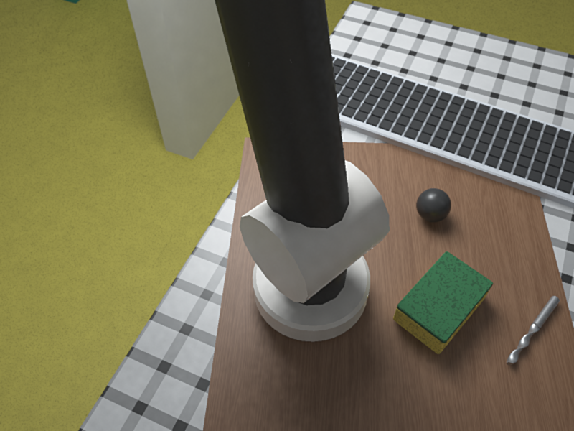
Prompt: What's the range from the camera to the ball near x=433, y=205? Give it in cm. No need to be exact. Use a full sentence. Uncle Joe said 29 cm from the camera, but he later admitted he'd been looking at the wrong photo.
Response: The camera is separated from the ball near x=433, y=205 by 68 cm.

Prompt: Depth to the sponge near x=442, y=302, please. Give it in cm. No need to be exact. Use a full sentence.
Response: The sponge near x=442, y=302 sits 61 cm from the camera.

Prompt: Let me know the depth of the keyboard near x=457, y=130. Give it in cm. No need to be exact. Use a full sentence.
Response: The depth at the keyboard near x=457, y=130 is 78 cm.

